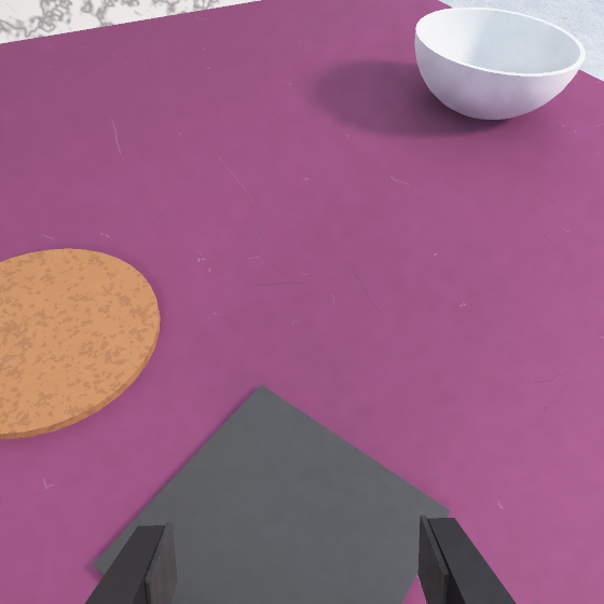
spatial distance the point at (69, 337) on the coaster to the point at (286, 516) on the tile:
4.3 inches
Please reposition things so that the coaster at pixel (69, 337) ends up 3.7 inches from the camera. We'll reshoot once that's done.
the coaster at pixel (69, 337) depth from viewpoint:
8.1 inches
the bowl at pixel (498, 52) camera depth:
14.6 inches
